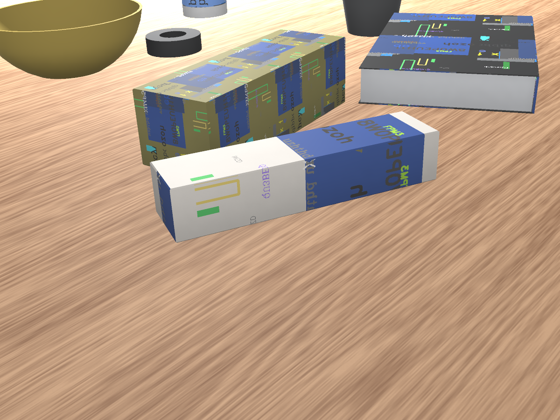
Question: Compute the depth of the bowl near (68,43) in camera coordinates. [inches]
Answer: Around 27.7 inches.

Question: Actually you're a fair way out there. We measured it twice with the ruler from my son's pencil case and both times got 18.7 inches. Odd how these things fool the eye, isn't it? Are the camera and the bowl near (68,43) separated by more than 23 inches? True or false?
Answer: False.

